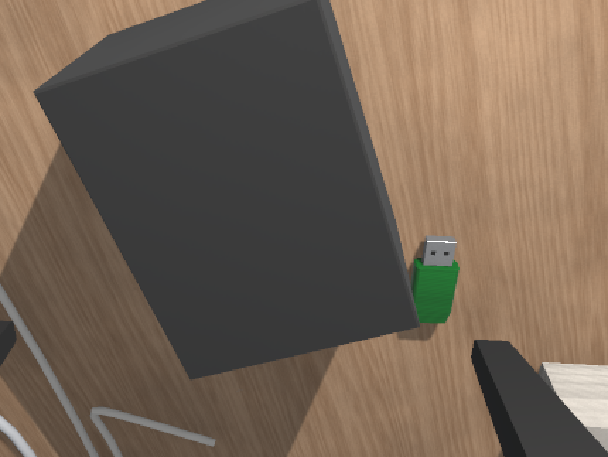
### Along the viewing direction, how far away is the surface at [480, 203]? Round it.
25 cm.

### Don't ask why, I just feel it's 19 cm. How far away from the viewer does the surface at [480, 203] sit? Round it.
25 cm.

